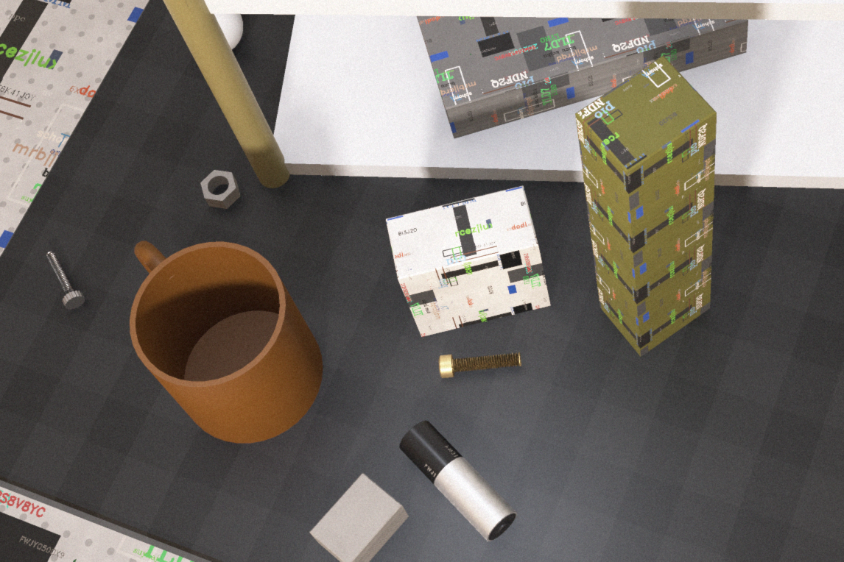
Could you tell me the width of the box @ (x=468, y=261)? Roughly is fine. 7 cm.
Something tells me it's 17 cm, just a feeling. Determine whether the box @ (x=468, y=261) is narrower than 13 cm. Yes.
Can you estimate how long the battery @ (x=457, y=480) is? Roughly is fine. 7 cm.
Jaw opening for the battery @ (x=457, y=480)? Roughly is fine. 2 cm.
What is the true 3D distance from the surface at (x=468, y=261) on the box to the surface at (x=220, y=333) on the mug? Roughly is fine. 17 cm.
